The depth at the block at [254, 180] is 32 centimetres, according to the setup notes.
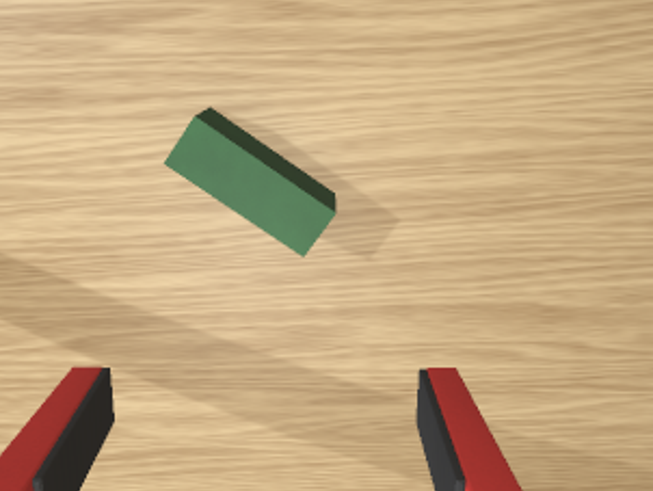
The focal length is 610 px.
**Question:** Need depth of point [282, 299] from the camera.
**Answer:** roughly 39 centimetres

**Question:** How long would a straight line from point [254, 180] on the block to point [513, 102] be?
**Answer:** roughly 15.8 centimetres

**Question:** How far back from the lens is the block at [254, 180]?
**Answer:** 32 centimetres

